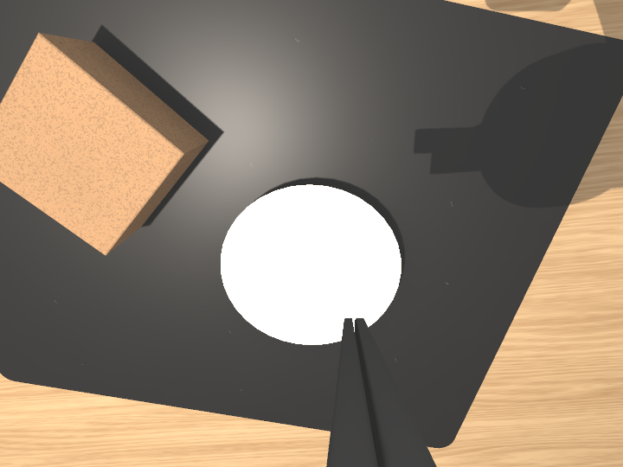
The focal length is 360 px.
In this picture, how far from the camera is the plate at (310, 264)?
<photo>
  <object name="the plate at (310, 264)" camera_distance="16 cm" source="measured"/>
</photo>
No need to estimate: it's 16 cm.
